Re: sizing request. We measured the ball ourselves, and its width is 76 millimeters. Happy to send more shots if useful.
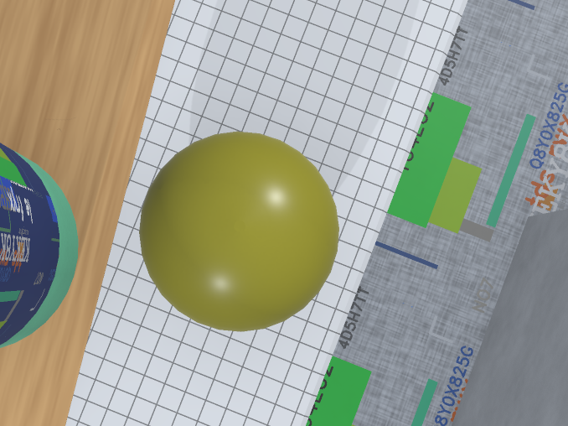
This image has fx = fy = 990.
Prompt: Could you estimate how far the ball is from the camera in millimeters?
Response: 355 millimeters

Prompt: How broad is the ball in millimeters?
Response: 76 millimeters

